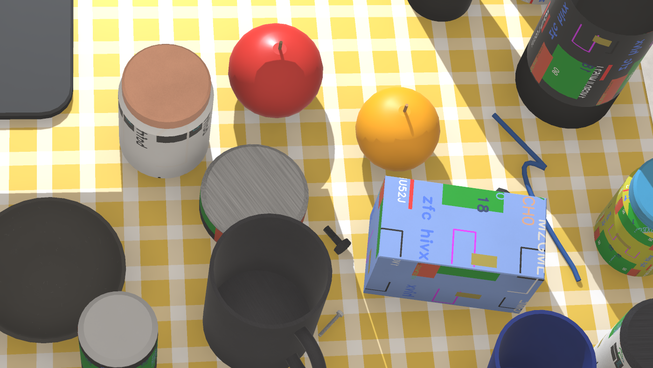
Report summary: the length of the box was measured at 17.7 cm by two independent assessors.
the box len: 17.7 cm
